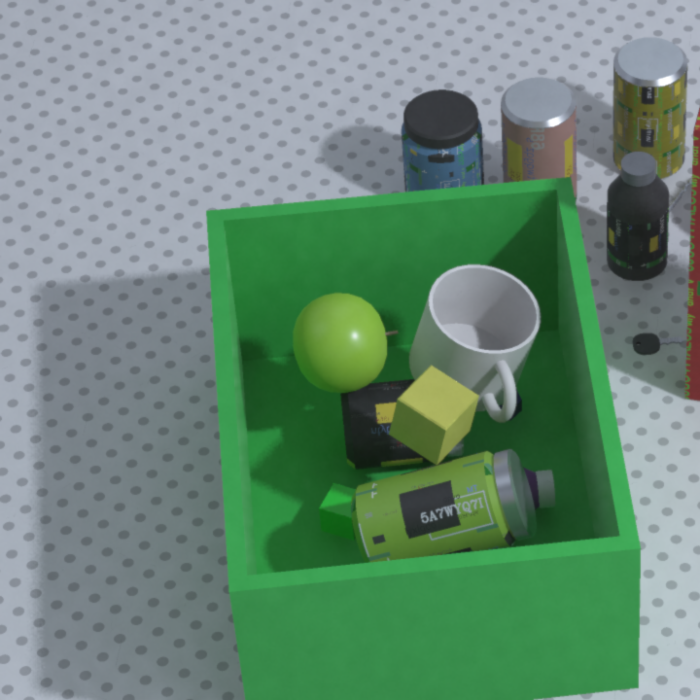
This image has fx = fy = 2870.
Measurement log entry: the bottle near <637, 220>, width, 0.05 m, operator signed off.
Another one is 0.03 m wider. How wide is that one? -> 0.08 m
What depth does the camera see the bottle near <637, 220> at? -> 2.34 m
